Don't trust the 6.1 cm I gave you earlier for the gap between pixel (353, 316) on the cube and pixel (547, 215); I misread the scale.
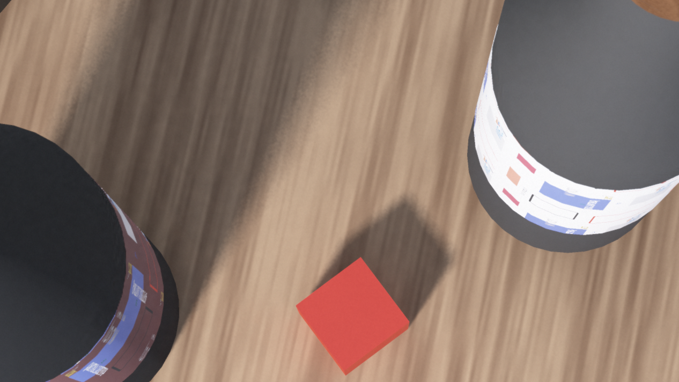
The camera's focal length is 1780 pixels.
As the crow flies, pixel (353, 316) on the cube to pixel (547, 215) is 6.8 cm.
